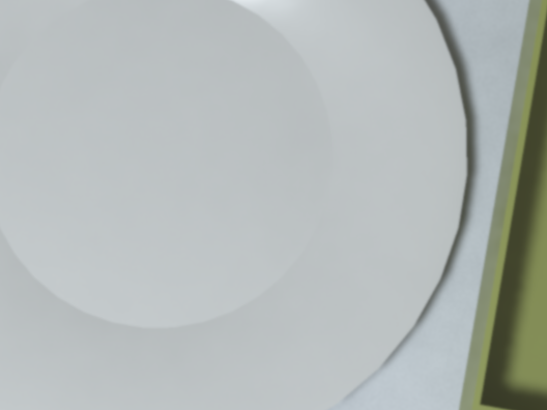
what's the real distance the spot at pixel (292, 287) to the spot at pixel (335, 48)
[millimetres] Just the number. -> 80
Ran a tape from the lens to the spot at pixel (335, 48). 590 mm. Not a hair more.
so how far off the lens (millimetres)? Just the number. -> 590
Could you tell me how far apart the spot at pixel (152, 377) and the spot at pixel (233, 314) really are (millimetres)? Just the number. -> 33
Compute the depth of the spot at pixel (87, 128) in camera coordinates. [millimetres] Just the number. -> 591
